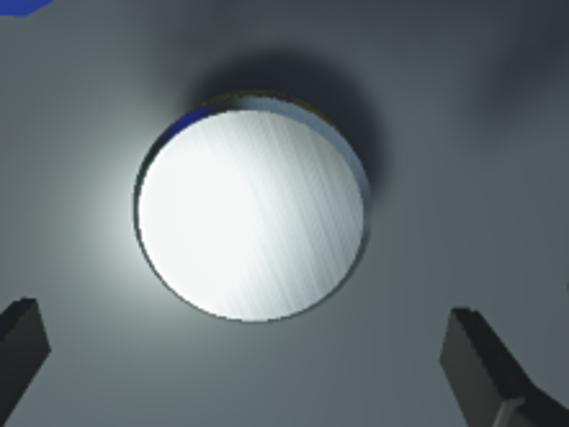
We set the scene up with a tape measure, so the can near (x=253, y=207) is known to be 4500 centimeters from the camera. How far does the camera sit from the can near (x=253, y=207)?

4500 centimeters can't be right. It looks like about 15.2 centimeters.

